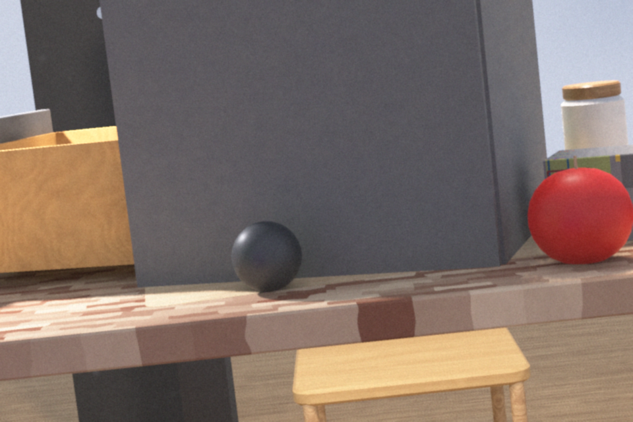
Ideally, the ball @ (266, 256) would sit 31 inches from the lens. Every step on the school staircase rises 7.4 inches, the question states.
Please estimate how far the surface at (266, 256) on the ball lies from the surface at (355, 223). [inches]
The distance is about 3.7 inches.
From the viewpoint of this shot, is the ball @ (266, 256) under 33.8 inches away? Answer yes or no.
No
